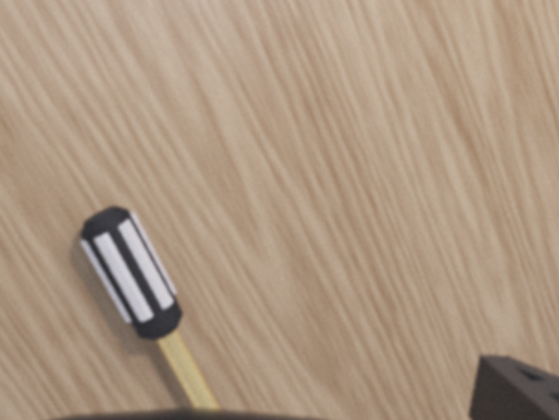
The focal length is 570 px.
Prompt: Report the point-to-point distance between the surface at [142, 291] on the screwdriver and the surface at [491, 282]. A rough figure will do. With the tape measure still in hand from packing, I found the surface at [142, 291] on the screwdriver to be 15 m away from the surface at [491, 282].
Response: That 15 m doesn't fit this picture. I'd estimate 15 centimetres.

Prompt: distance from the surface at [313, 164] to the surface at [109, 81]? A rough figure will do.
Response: My estimate is 8 centimetres.

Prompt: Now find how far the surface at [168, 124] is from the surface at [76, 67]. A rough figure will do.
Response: I get 3 centimetres.

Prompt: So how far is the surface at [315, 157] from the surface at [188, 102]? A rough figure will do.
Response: About 5 centimetres apart.

